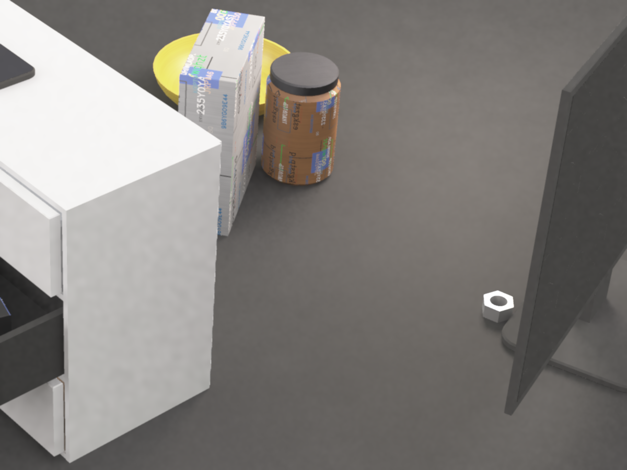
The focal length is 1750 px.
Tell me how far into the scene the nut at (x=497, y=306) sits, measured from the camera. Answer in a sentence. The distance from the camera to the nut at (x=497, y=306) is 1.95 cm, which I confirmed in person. About 1.95 metres, going by the photo. Is 1.95 cm a typo?
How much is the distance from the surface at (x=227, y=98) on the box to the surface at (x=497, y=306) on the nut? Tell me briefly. Roughly 0.38 metres in a straight line.
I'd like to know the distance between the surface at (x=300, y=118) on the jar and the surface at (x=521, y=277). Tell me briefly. Roughly 0.32 metres.
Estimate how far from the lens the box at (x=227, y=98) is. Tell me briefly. 1.94 metres.
